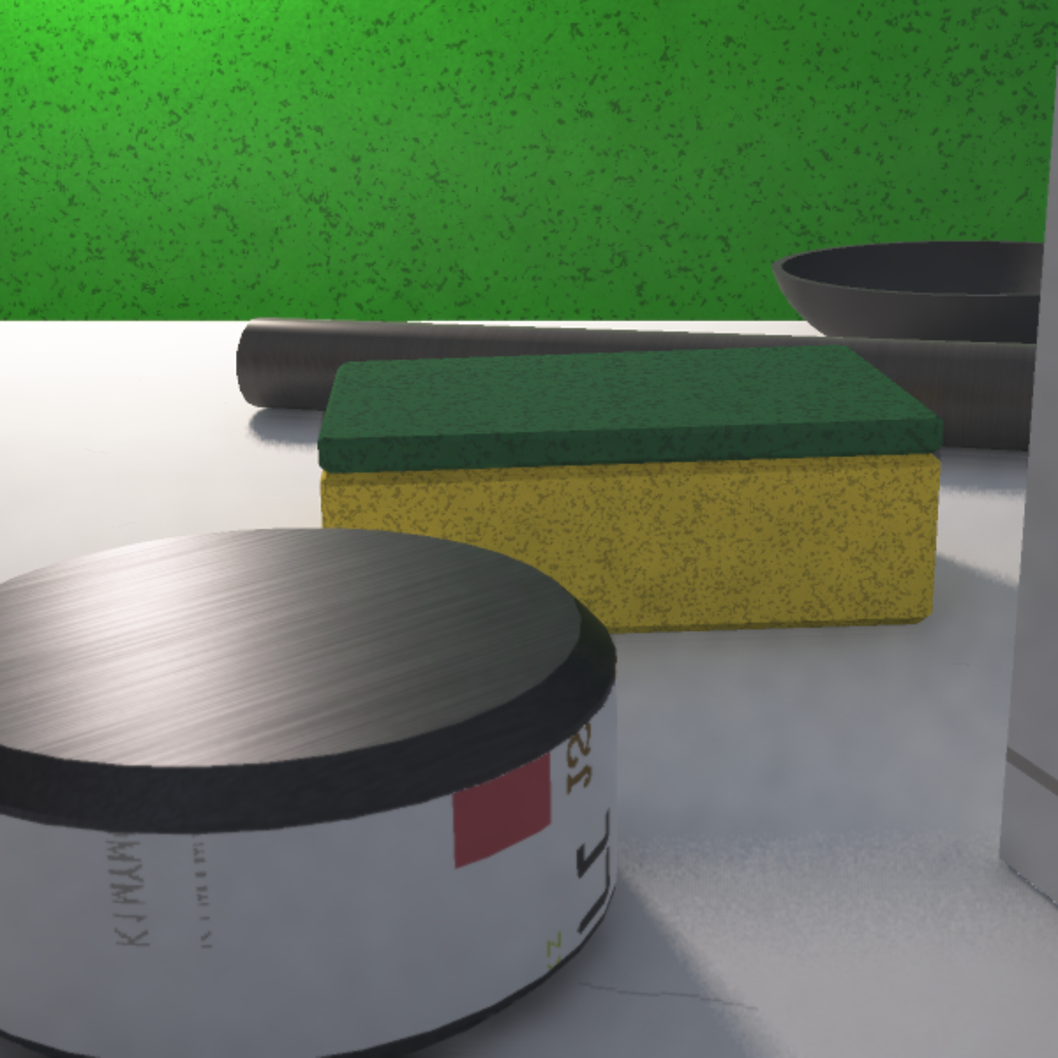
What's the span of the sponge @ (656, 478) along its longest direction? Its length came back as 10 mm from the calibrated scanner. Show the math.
10 mm can't be right, so I'll go by the picture.
Depth ~ 27.3 cm
Edges: (321, 502), (938, 482)
Apparent size = sqrt((938 - 321)**2 + (502 - 482)**2) = 617 px
Focal length ~ 1640 px
Actual size = depth * apparent size / focal length = 27.3 * 617 / 1640 = 10.3 cm
